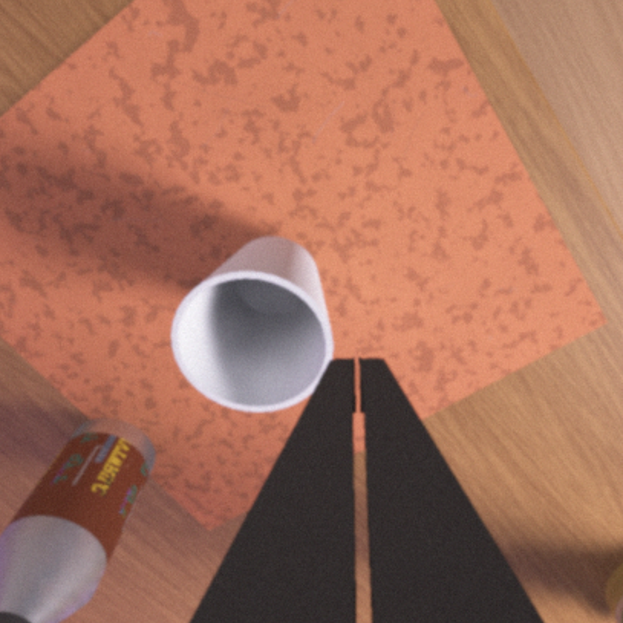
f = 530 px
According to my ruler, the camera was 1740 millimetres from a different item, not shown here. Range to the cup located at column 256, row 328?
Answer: 308 millimetres
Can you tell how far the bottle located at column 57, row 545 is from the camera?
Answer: 284 millimetres
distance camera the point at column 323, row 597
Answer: 68 millimetres
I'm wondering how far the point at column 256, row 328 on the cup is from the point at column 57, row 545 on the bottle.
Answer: 148 millimetres
